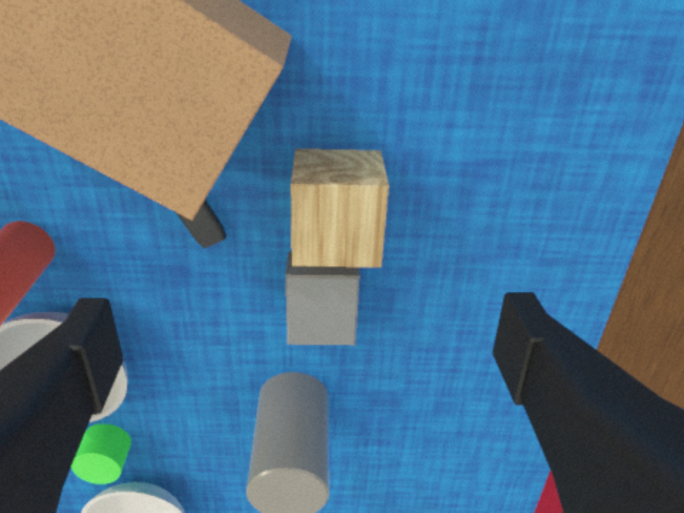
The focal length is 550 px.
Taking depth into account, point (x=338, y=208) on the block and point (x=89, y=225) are 14.9 cm apart.
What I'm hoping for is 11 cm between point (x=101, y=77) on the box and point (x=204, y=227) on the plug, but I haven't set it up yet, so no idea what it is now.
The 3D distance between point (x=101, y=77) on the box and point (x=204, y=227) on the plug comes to 10.9 cm.
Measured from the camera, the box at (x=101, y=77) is 20.3 cm away.
